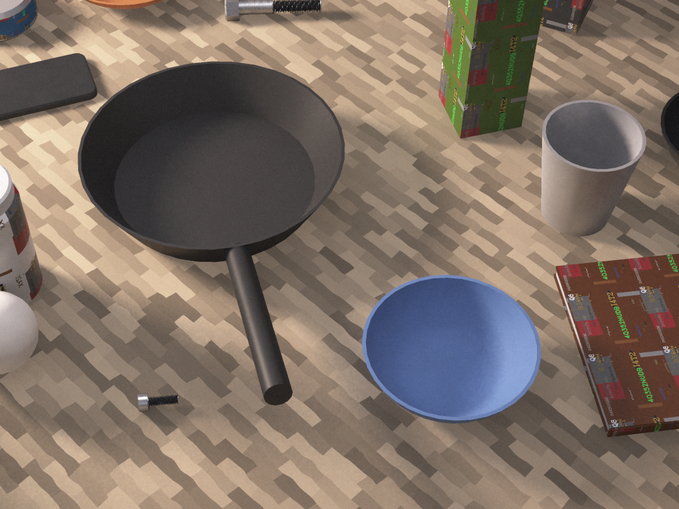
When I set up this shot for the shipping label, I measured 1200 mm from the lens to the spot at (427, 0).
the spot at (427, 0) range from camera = 1200 mm.
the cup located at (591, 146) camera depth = 996 mm.
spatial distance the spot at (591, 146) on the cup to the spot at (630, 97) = 141 mm.
